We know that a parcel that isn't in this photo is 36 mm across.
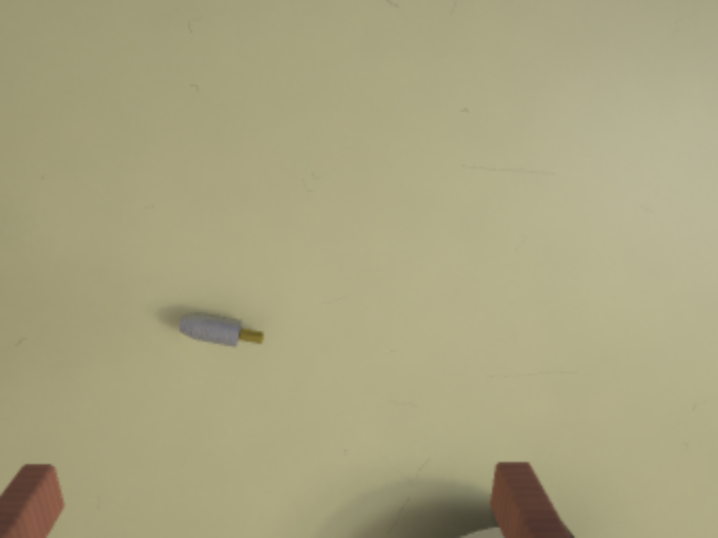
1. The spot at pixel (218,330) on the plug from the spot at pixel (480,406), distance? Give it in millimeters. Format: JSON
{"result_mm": 129}
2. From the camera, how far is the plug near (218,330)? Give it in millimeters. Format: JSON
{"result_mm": 226}
